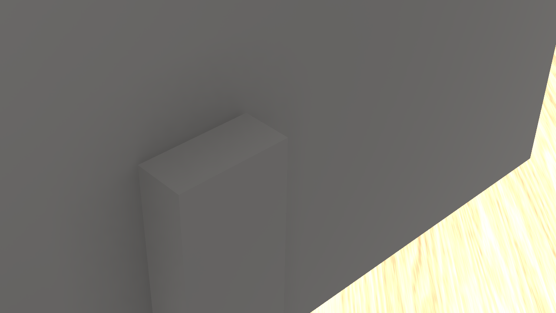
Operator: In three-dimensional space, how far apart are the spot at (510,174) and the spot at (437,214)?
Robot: ~294 mm
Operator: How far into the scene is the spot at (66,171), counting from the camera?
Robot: ~300 mm
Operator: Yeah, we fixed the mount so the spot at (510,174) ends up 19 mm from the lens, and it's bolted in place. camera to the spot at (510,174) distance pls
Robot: About 794 mm, going by the photo. Is 19 mm a typo?
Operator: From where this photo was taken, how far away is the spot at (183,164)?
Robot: ~322 mm
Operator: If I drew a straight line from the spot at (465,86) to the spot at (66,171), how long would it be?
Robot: ~259 mm
